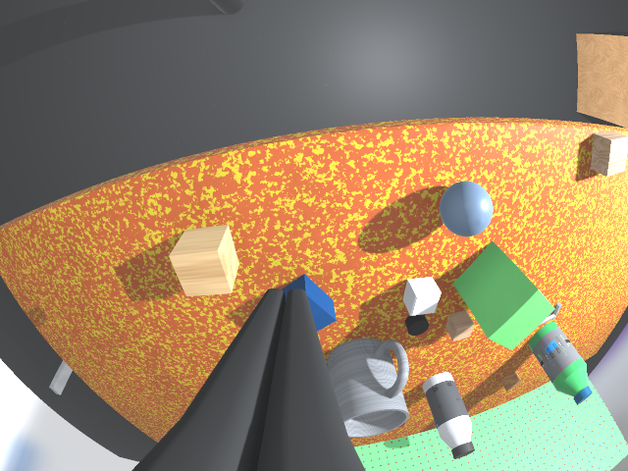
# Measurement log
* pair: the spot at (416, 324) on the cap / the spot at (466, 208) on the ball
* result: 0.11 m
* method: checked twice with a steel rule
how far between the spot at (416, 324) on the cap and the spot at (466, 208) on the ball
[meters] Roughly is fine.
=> It comes to 0.11 m.
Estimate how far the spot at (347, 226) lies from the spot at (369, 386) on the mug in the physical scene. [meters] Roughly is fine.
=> It comes to 0.12 m.
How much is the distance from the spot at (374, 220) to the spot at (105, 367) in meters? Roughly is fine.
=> Straight line: 0.33 m.
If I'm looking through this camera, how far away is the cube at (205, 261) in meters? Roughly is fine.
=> 0.14 m from the camera.
